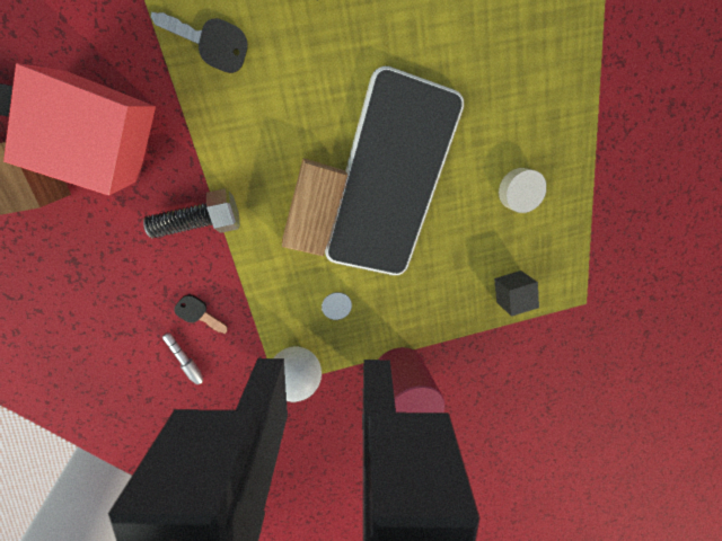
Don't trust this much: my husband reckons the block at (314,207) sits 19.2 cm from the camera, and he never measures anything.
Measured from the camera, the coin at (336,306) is 32.4 cm away.
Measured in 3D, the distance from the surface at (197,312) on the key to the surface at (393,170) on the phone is 18.3 cm.
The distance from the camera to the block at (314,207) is 27.4 cm.
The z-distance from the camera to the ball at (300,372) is 30 cm.
